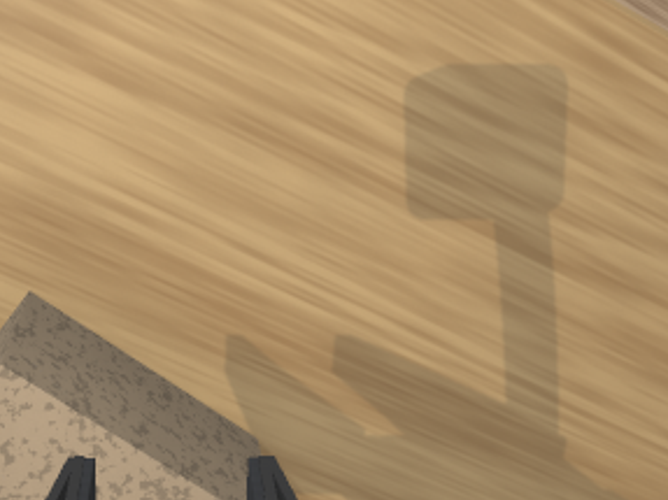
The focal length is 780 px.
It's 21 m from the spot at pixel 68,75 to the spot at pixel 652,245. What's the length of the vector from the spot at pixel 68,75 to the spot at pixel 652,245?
Roughly 21.2 centimeters. The 21 m figure must have the wrong number or unit.

